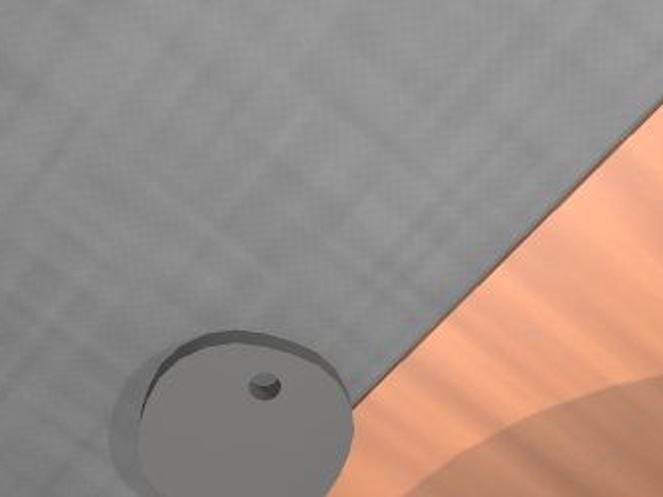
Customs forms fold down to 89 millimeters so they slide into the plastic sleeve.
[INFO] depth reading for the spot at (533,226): 130 millimeters
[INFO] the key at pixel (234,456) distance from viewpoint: 133 millimeters
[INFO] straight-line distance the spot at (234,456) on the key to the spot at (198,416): 7 millimeters
